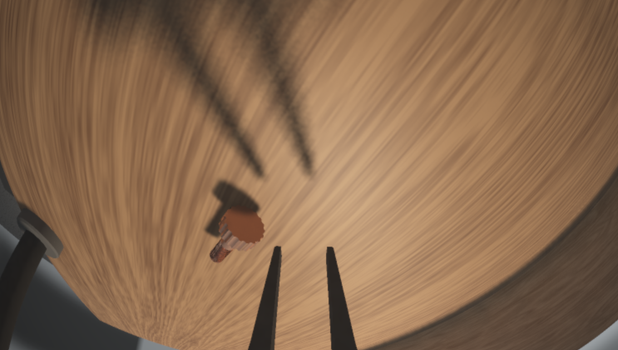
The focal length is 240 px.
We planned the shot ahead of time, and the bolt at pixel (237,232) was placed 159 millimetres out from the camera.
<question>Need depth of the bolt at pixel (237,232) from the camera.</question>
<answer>159 millimetres</answer>
